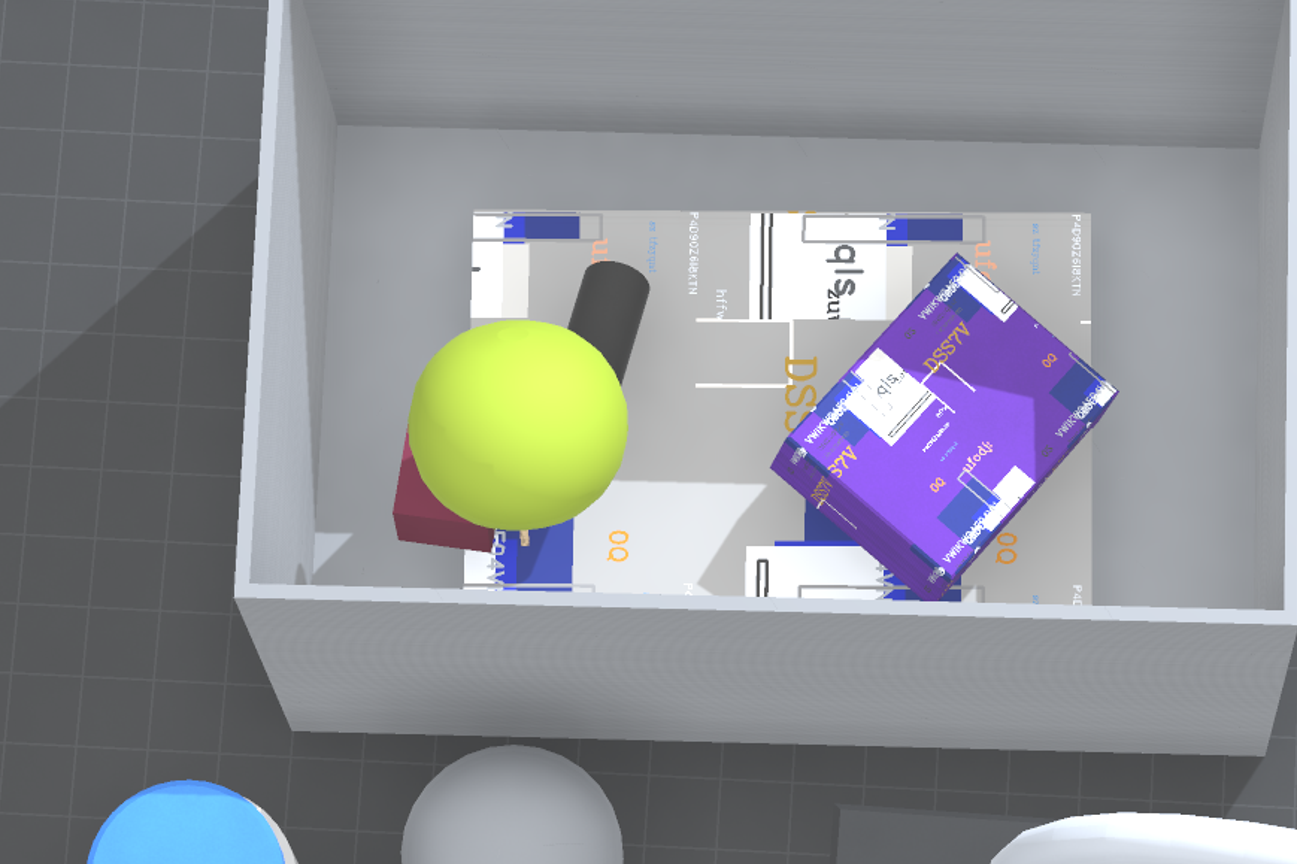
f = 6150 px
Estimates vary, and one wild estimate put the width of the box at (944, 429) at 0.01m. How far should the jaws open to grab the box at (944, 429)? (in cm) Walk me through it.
Distance from the camera ≈ 187.5 cm
Endpoints: (848, 535), (1037, 322)
Span in pixels = √((1037 − 848)² + (535 − 322)²) = 285 px
True span = distance from the camera × span in pixels ÷ focal length = 187.5 × 285 ÷ 6150 = 8.7 cm
